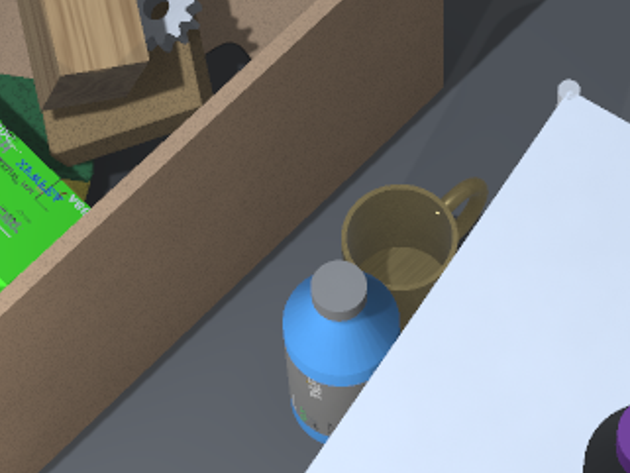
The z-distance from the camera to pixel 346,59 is 184 centimetres.
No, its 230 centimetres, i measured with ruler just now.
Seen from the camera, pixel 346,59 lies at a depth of 230 centimetres.
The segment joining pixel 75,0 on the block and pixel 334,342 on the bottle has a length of 29 centimetres.
